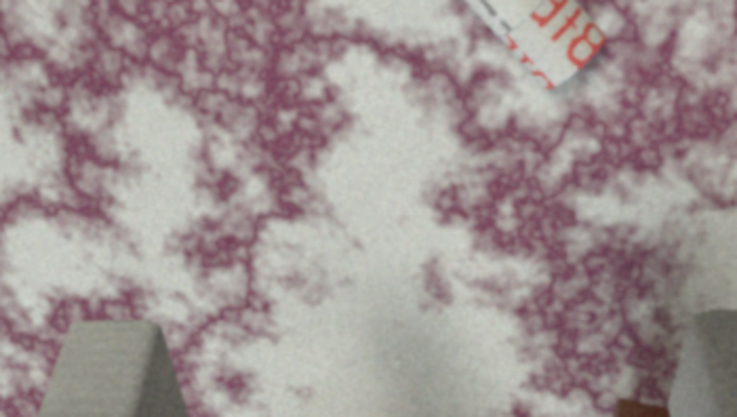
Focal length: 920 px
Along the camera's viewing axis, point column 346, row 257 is 25 centimeters out.
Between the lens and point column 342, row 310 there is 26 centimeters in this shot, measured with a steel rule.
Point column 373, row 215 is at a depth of 25 centimeters.
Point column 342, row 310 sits 26 centimeters from the camera.
